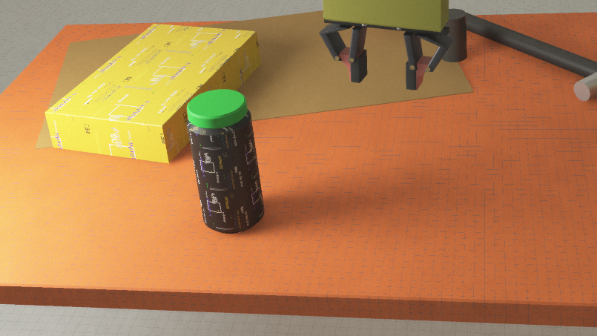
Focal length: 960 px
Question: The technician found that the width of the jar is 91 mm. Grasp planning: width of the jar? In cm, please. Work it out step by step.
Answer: True size ~ 9.1 cm (from the question)
There's nothing to calculate: the width is 9.1 cm.
